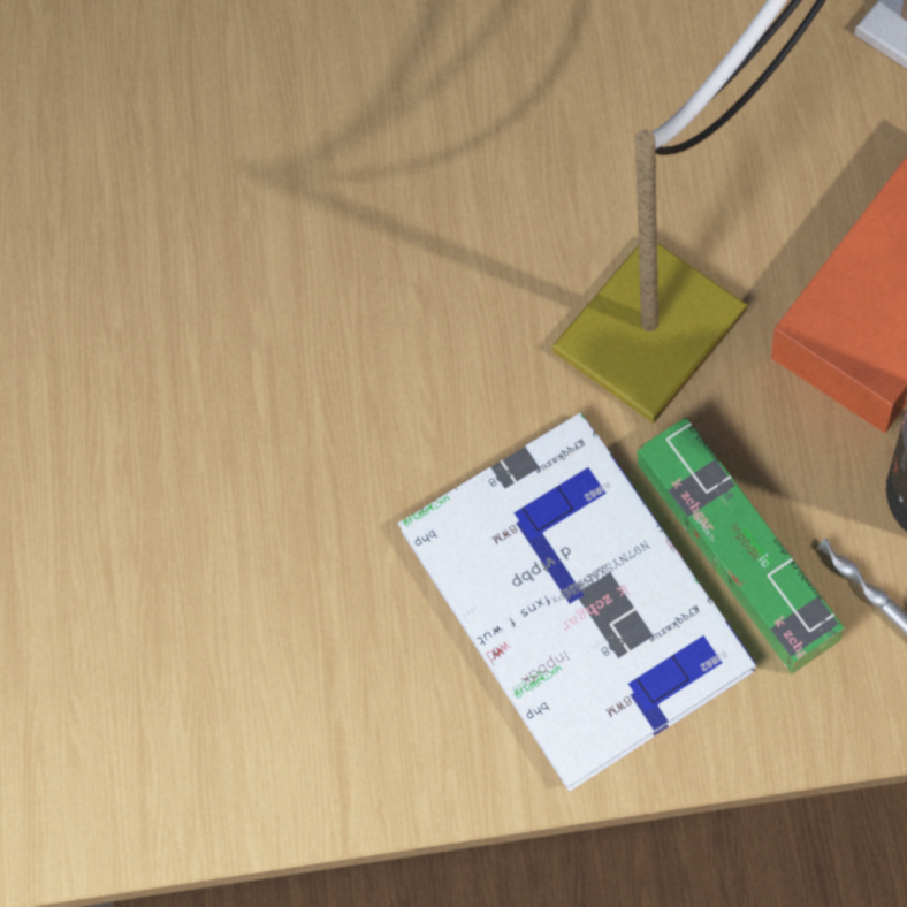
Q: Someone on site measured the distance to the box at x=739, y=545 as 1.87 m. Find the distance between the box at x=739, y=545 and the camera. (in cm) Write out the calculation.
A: Distance from the camera = 187.0 cm (your figure)
So the depth is 187.0 cm.
